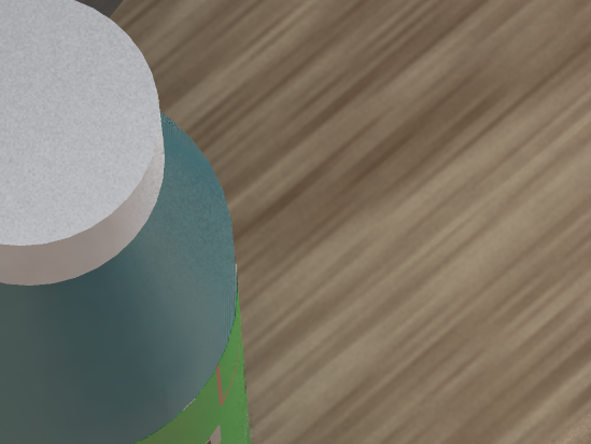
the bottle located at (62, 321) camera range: 526mm
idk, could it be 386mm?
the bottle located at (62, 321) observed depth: 526mm
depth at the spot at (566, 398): 644mm
